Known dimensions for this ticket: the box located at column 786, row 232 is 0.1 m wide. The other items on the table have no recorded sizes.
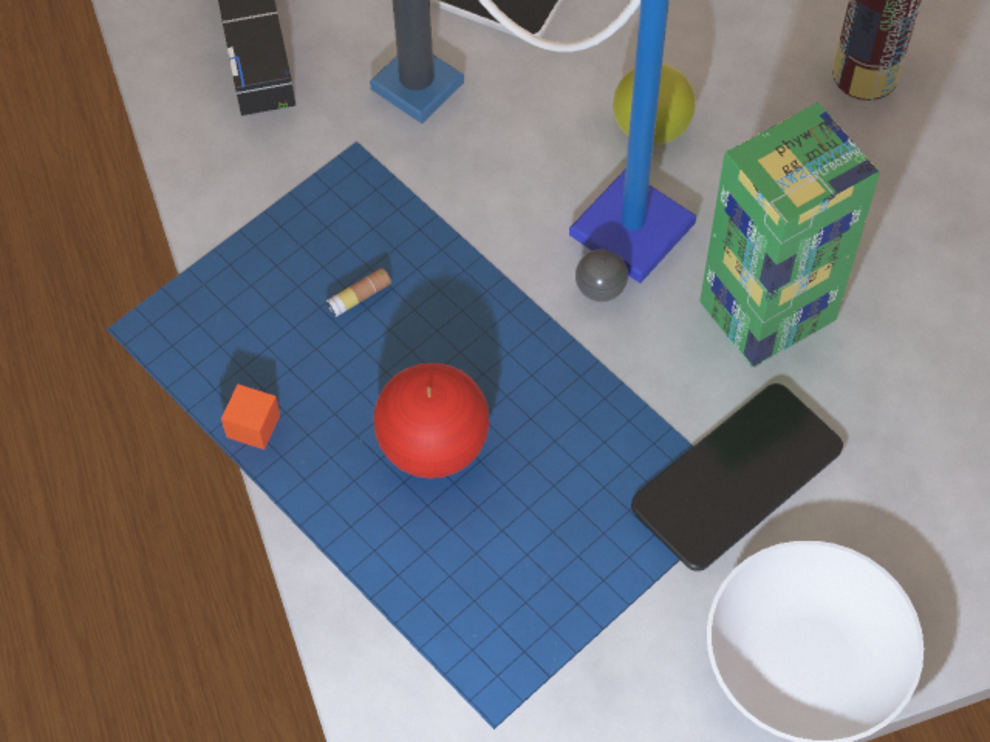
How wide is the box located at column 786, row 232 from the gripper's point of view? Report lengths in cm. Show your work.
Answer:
Physical size = 10.0 cm (your figure)
There's nothing to calculate: the width is 10.0 cm.
